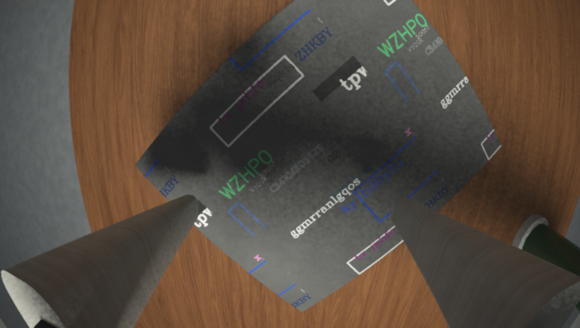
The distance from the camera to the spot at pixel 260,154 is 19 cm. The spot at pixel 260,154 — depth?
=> 19 cm
